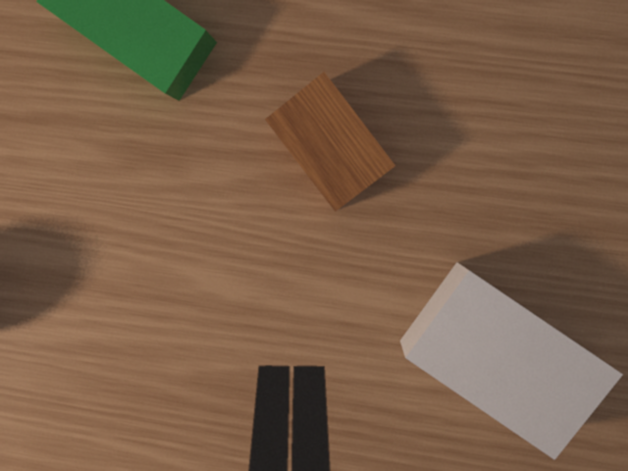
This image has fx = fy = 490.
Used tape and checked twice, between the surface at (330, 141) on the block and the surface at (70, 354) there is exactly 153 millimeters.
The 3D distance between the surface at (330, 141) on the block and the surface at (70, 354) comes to 153 millimeters.
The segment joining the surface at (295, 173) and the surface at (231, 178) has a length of 28 millimeters.
